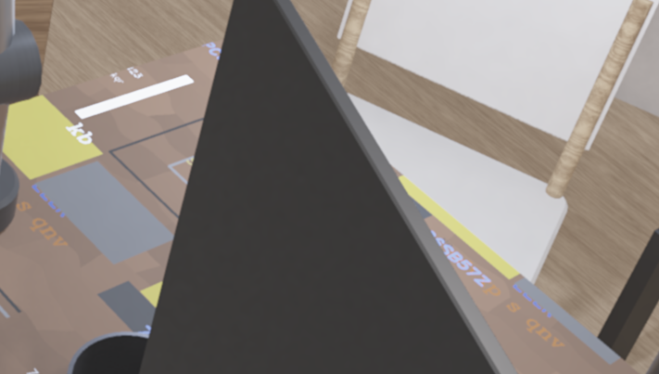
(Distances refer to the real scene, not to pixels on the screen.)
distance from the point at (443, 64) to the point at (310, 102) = 62.6 in
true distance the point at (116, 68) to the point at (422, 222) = 97.8 in
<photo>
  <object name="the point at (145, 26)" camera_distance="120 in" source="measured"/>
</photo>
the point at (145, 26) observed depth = 120 in
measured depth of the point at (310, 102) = 22 in
